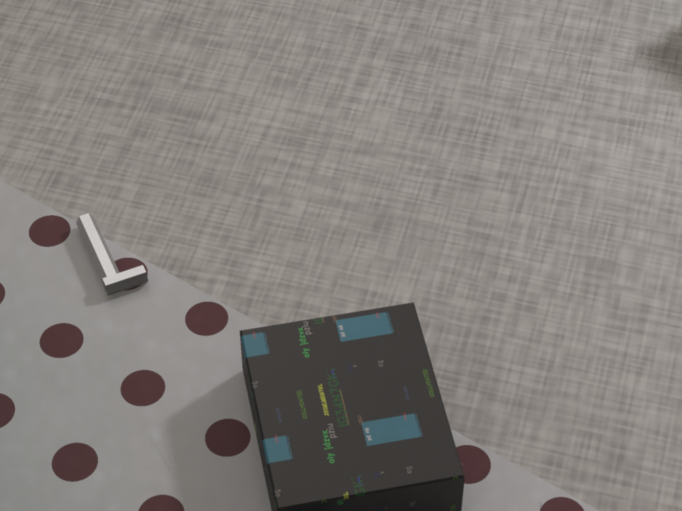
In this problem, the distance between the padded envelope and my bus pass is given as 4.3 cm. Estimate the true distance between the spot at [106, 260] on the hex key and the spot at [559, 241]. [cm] About 19.9 cm.
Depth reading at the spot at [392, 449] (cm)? About 66.4 cm.
